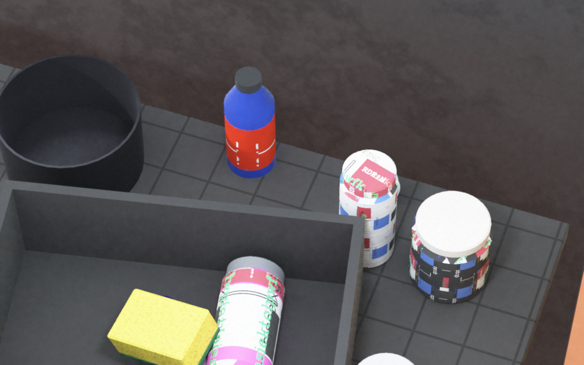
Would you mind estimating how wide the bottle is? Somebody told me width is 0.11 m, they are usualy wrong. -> About 0.06 m
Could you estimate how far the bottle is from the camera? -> About 2.1 m
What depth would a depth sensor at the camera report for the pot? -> About 2.23 m
